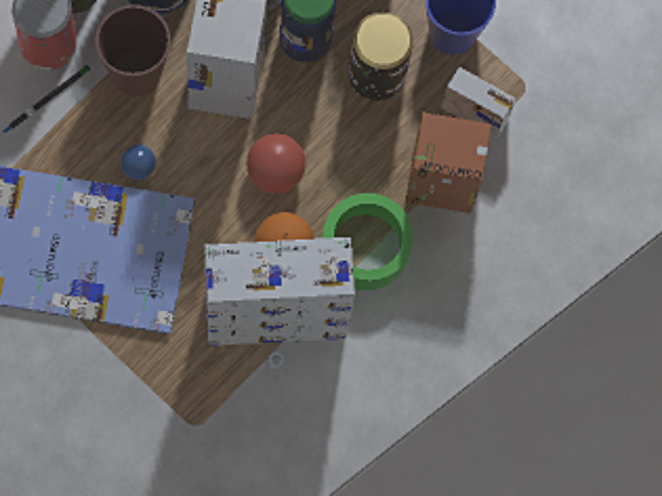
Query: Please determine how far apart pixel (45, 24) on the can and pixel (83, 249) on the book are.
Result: 26 cm
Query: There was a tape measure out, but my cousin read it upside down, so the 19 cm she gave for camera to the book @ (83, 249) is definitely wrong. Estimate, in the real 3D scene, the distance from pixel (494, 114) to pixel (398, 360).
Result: 29 cm
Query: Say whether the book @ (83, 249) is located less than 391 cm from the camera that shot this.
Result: yes
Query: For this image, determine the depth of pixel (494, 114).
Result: 291 cm
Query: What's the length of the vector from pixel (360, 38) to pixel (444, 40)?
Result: 12 cm
